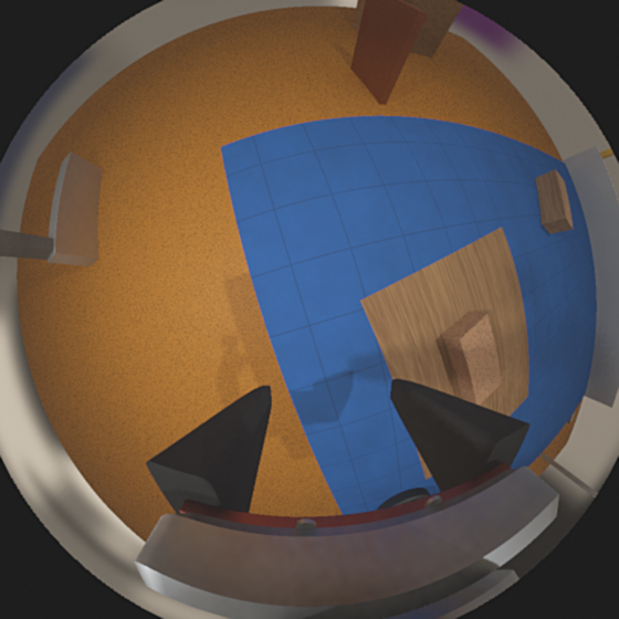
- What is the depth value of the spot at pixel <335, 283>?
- 18.6 centimetres
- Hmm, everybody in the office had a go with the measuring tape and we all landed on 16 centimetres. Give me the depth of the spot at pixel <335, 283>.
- 16 centimetres
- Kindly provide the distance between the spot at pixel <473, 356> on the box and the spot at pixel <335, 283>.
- 13.5 centimetres
